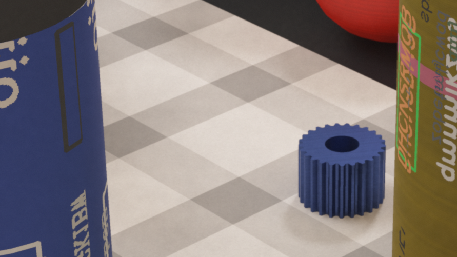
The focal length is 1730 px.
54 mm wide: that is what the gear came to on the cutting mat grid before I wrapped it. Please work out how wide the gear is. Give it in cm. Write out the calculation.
Actual span ≈ 5.4 cm (as stated)
Answer: 5.4 cm
